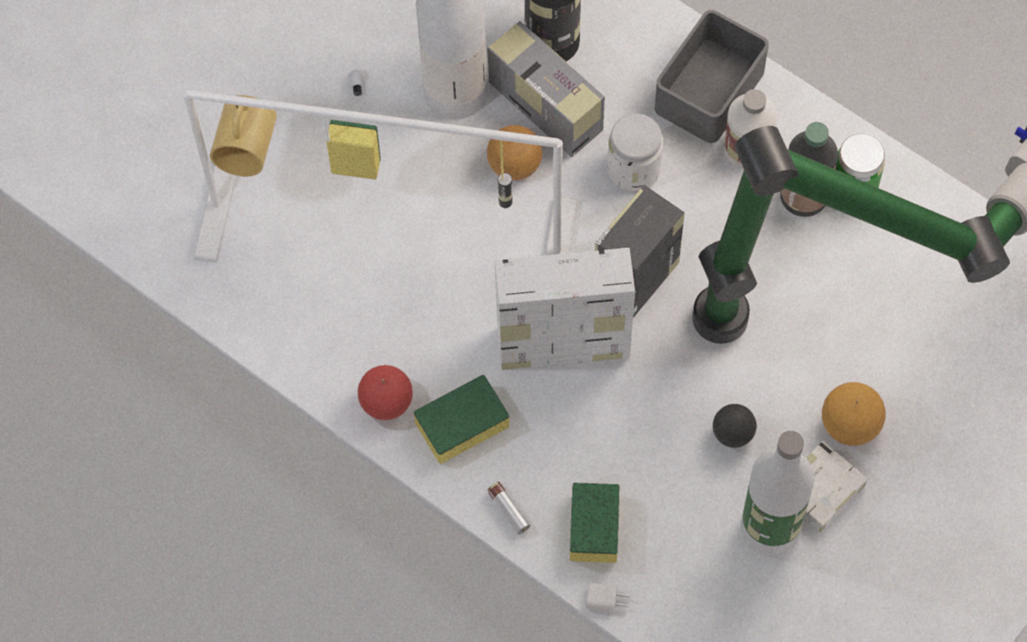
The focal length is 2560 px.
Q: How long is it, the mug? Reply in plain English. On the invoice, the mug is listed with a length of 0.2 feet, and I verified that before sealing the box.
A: It's 0.2 feet long.
